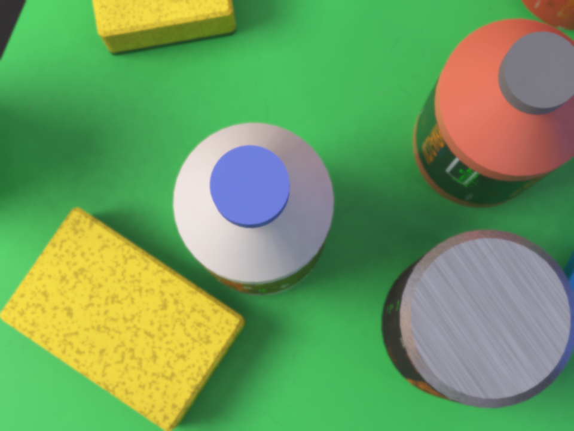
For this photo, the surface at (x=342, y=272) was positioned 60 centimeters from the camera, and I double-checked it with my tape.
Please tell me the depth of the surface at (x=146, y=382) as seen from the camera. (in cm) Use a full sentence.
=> The surface at (x=146, y=382) has a depth from the camera of 56 centimeters.
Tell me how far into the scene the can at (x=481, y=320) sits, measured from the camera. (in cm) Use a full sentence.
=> The can at (x=481, y=320) sits 49 centimeters from the camera.
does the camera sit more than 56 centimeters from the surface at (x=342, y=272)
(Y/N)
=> Y.
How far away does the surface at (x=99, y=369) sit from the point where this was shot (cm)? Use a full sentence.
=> The camera sees the surface at (x=99, y=369) at a depth of 56 centimeters.
